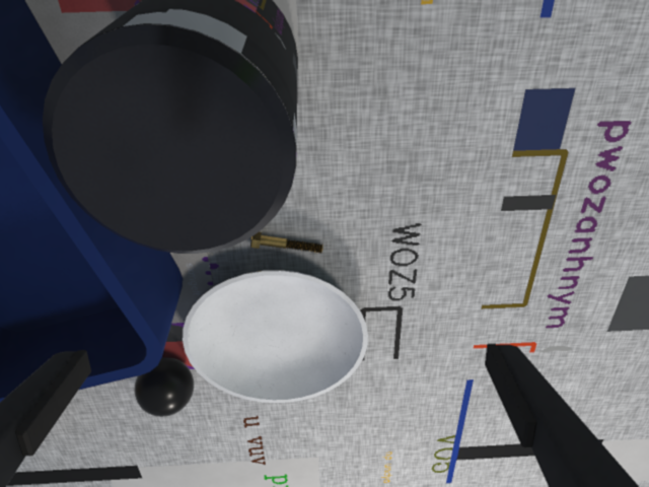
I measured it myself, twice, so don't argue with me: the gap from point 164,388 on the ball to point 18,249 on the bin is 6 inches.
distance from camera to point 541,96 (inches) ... 13
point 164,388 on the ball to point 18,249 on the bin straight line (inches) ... 6
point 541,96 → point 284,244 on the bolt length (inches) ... 8
